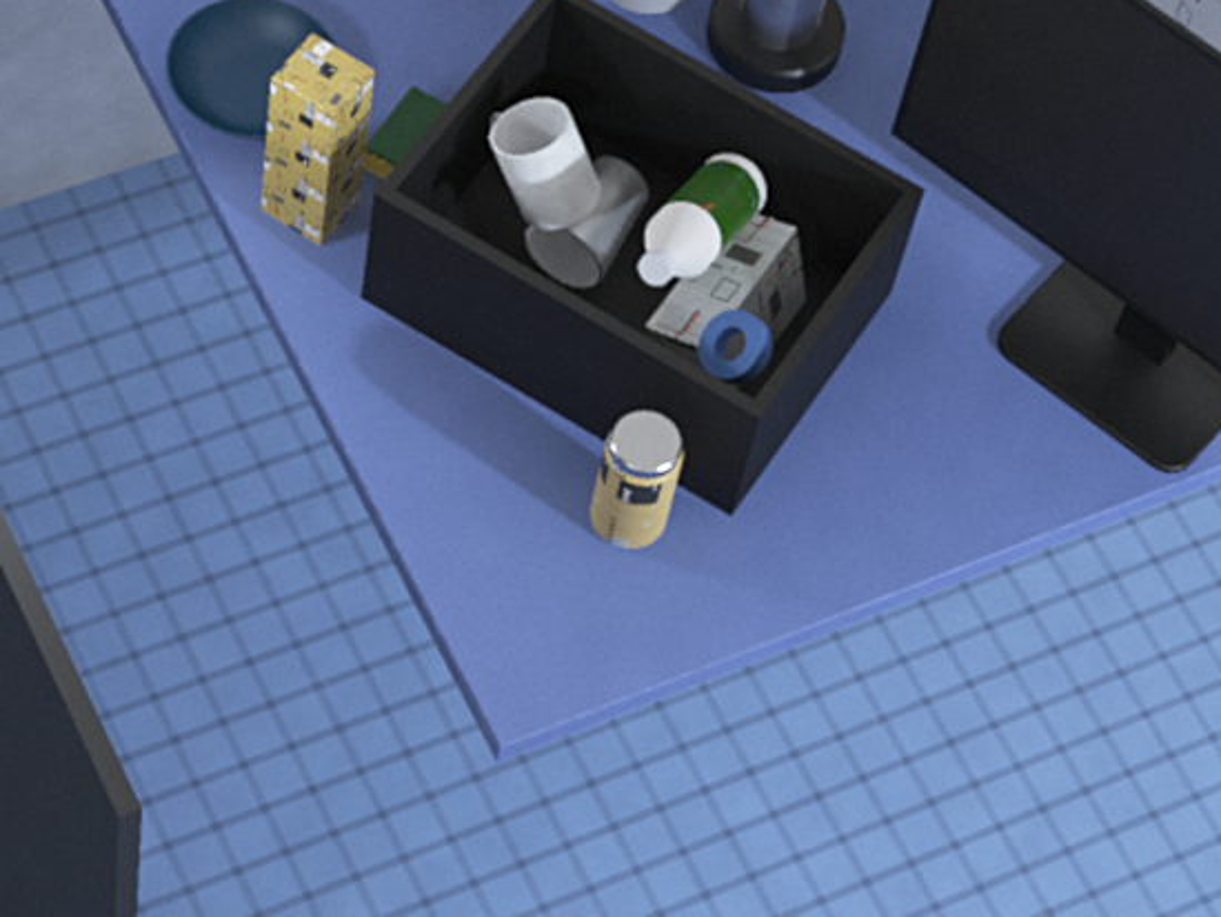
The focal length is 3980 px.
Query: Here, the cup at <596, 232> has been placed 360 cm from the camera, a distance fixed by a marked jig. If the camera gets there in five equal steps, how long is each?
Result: 72 cm.
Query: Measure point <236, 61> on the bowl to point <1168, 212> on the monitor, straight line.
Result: 89 cm.
